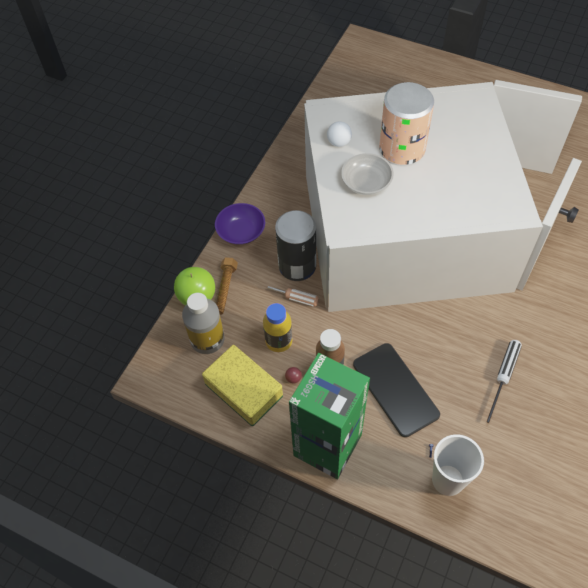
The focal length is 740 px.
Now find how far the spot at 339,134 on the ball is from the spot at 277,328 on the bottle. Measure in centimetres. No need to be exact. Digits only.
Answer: 32
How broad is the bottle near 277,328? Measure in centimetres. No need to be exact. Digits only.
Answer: 4
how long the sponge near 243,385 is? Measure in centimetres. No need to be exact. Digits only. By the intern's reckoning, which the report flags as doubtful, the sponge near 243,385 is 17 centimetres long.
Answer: 11
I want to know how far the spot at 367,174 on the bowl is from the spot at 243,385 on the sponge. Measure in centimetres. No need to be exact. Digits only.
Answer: 38
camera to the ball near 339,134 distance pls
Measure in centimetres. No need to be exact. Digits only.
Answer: 116
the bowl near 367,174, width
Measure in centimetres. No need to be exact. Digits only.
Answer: 8
